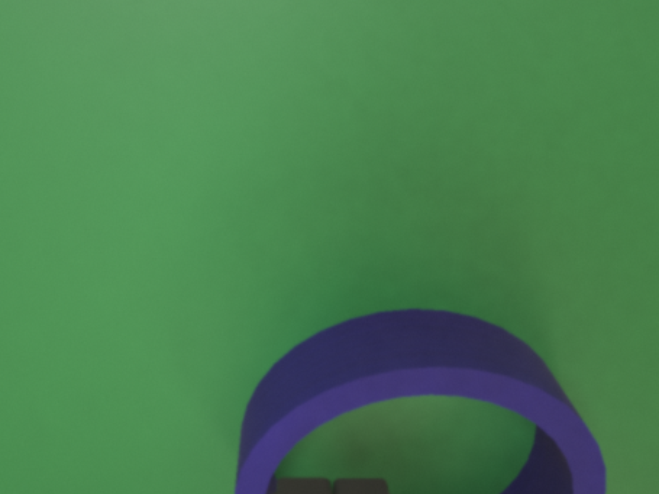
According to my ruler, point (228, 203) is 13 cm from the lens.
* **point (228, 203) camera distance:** 13 cm
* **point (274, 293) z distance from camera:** 14 cm
